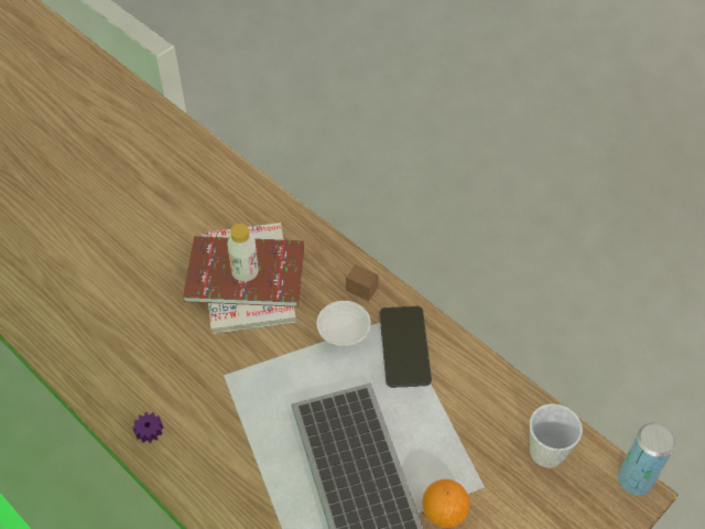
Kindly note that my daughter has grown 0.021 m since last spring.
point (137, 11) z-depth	3.6 m
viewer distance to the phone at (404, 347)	1.6 m
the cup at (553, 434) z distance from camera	1.5 m
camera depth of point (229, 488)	1.5 m
